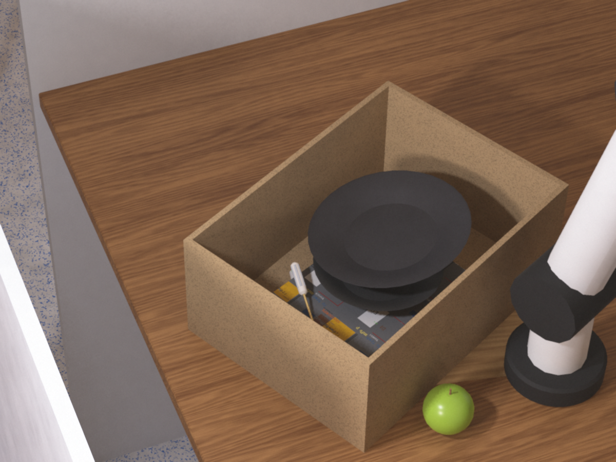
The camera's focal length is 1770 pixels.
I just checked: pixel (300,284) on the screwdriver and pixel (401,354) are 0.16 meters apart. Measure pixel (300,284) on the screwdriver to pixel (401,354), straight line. 0.16 meters
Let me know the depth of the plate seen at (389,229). 1.86 meters
